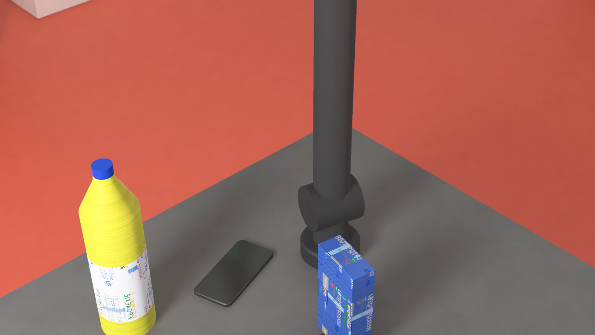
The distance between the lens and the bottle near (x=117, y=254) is 1.3 metres.
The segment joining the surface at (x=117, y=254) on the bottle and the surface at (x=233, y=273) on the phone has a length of 0.3 metres.
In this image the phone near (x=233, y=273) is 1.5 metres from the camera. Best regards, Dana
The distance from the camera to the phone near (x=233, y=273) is 1.5 metres.
